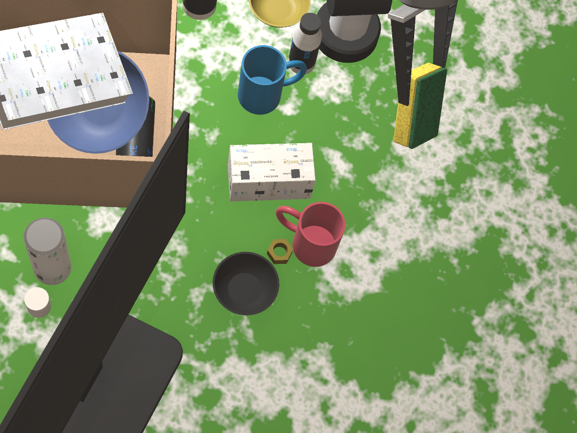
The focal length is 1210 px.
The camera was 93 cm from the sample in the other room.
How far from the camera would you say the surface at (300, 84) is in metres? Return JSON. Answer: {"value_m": 1.85}
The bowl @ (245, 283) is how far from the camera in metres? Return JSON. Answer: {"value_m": 1.73}
